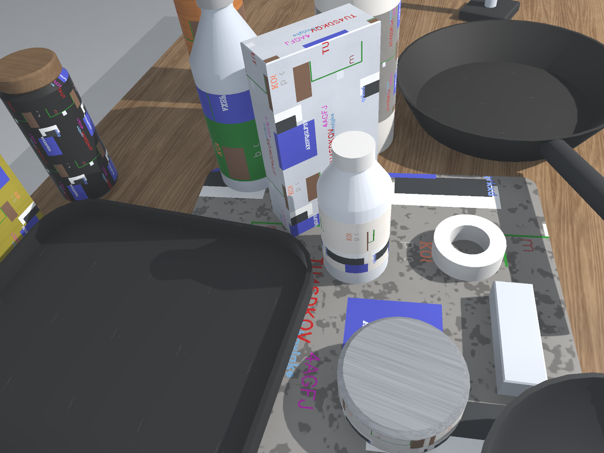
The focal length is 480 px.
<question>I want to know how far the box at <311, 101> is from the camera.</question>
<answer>About 35.7 centimeters.</answer>
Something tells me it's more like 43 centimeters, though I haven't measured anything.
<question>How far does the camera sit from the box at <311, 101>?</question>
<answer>The box at <311, 101> sits about 35.7 centimeters away.</answer>
